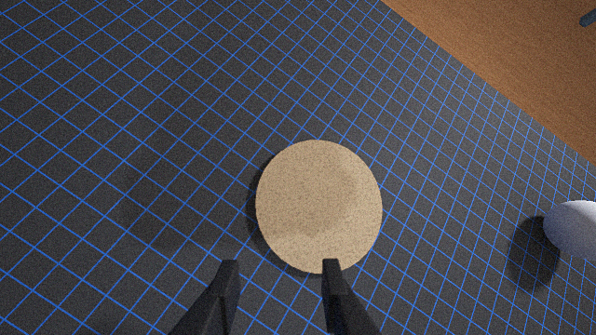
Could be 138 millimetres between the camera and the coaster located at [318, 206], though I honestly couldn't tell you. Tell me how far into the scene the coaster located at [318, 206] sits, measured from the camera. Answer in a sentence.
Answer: The coaster located at [318, 206] is at a depth of 150 millimetres.
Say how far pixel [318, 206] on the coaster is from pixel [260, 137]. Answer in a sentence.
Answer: The vector from pixel [318, 206] on the coaster to pixel [260, 137] has a length of 60 millimetres.
